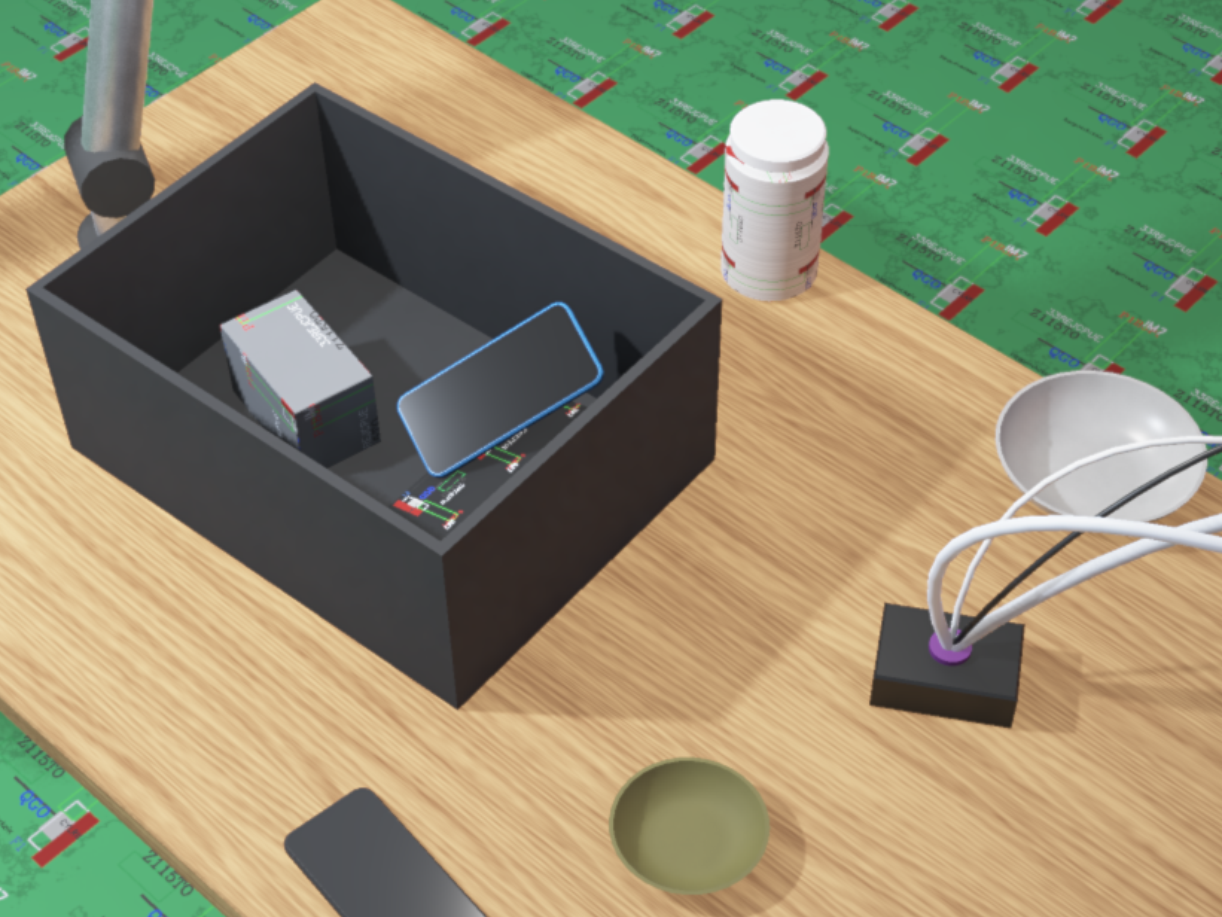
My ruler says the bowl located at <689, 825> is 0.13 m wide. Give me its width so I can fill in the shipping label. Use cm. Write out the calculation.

Real span = 13.0 cm (as stated)
Answer: 13.0 cm
